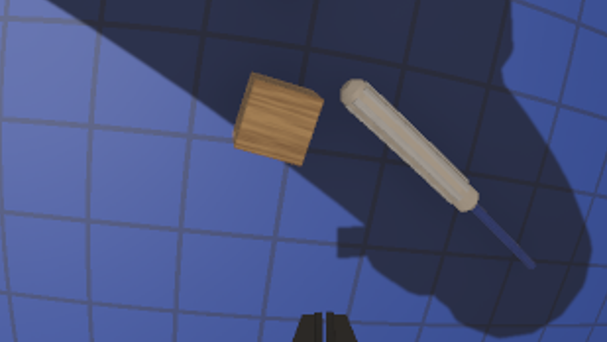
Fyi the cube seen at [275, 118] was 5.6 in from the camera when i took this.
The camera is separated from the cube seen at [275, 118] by 5.6 in.
